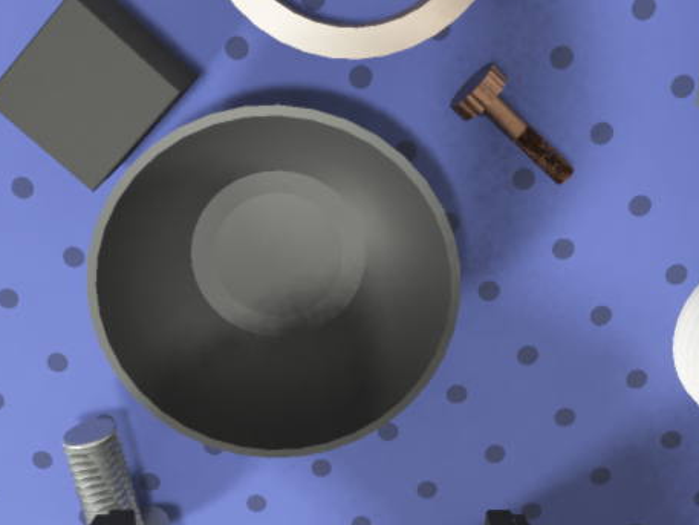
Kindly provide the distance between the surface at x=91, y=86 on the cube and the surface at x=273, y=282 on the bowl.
9.6 cm
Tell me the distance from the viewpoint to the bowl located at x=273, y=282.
30.3 cm
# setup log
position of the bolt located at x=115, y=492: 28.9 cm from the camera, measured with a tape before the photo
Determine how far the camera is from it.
28.9 cm
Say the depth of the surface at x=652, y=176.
28.6 cm
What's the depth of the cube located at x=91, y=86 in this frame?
23.1 cm
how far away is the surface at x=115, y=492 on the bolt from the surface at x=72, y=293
6.9 cm
